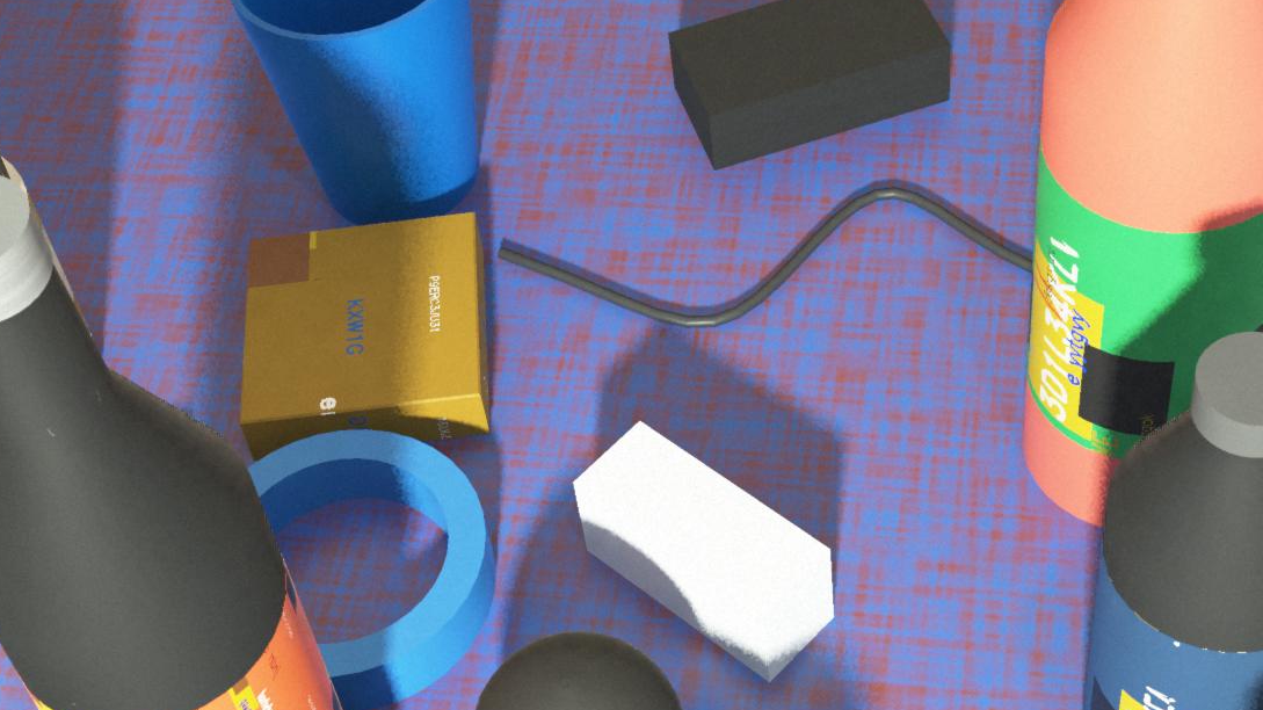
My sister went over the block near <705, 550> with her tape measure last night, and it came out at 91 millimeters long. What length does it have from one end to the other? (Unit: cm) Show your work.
True size: about 9.1 cm (as stated)
Answer: 9.1 cm
